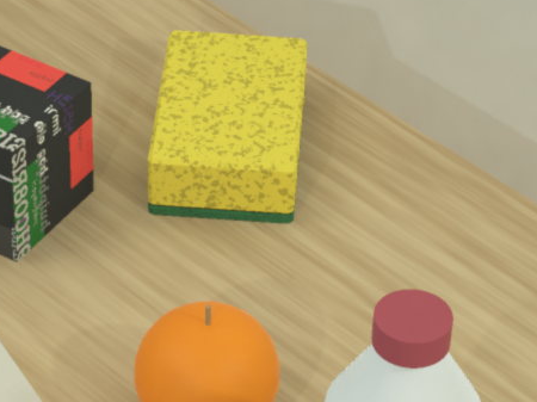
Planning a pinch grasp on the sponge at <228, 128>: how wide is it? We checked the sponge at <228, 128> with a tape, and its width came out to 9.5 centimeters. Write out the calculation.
Actual size = 9.5 cm (your figure)
There's nothing to calculate: the width is 9.5 cm.
